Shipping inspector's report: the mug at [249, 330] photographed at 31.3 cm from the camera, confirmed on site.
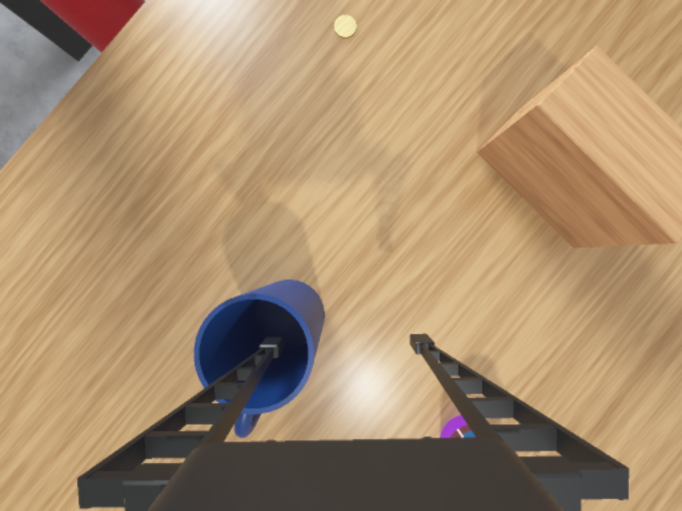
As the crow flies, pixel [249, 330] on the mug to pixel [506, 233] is 32.2 cm.
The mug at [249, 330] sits 31.3 cm from the camera.
